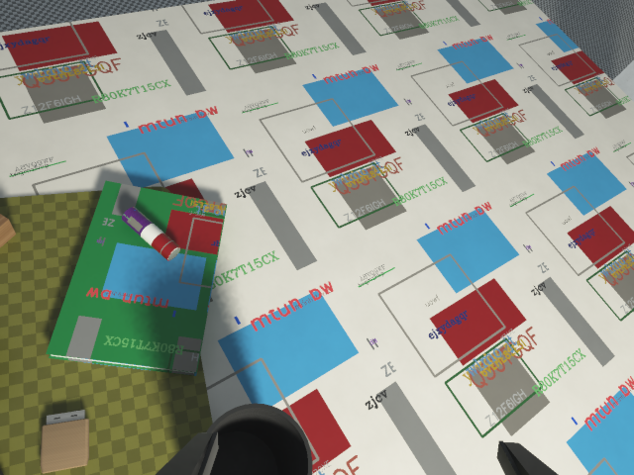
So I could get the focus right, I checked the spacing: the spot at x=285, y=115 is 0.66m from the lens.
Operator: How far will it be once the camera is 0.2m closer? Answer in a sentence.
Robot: Going by the figure you gave, it's 0.46m.
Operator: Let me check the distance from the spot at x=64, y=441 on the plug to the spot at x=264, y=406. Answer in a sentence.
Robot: A straight line from the spot at x=64, y=441 on the plug to the spot at x=264, y=406 would be 0.18m long.
